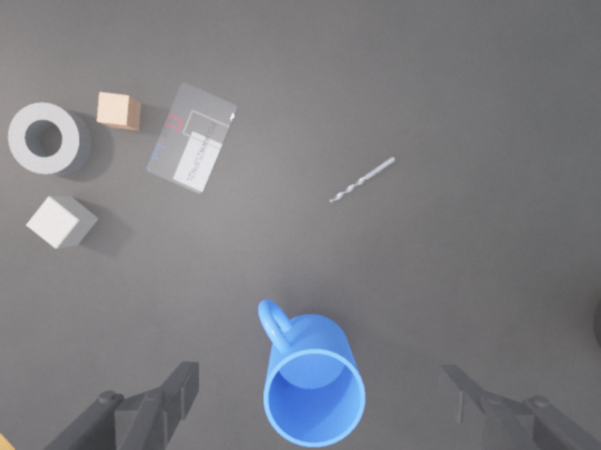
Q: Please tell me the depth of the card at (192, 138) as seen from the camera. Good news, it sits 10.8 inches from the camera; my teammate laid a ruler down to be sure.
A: 10.8 inches
